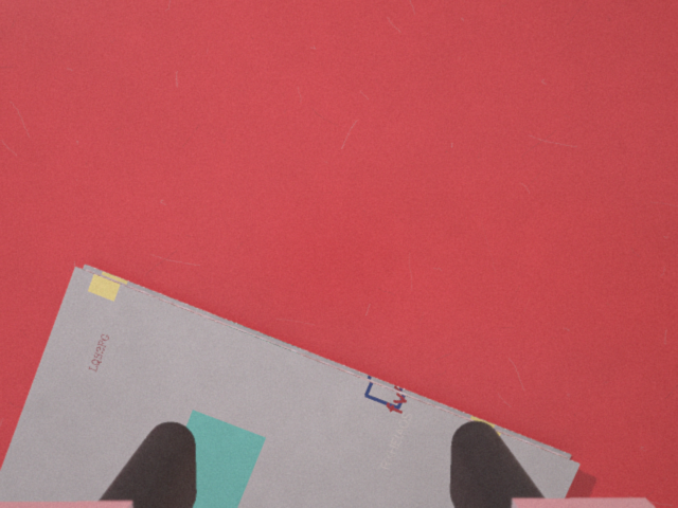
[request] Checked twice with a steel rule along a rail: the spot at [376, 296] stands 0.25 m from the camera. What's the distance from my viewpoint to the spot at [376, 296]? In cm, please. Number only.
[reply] 25
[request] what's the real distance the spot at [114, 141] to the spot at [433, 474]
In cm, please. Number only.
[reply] 20.3
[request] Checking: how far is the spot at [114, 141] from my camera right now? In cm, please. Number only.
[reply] 24.2
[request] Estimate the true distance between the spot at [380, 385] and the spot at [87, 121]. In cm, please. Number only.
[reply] 17.2
